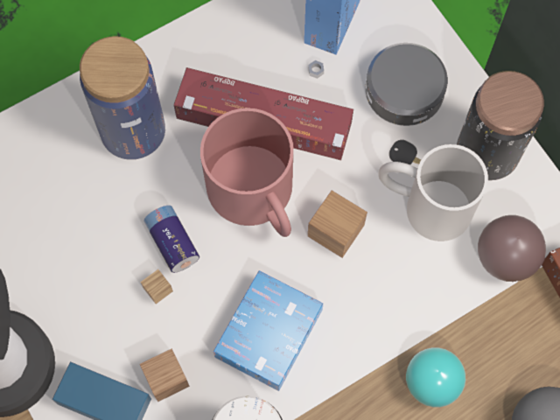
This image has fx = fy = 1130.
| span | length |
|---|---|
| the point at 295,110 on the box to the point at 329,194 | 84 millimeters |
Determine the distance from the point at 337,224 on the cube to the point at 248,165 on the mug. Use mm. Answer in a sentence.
The Euclidean distance from the point at 337,224 on the cube to the point at 248,165 on the mug measures 104 millimeters.
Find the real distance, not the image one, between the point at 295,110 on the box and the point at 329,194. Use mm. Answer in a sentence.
The segment joining the point at 295,110 on the box and the point at 329,194 has a length of 84 millimeters.
